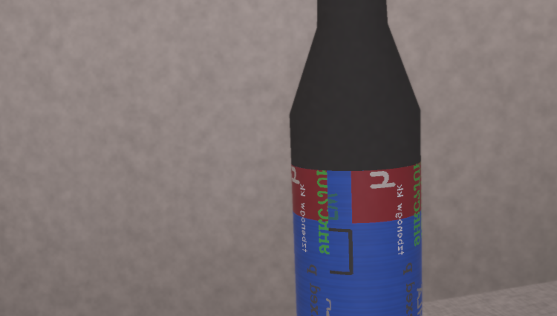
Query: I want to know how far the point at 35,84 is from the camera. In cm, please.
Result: approx. 272.4 centimetres
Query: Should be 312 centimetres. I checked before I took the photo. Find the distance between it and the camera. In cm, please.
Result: 312 centimetres
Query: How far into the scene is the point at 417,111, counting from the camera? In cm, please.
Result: approx. 29.3 centimetres
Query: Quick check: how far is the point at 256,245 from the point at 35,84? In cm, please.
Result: approx. 146.2 centimetres
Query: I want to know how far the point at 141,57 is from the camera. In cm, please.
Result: approx. 299.5 centimetres
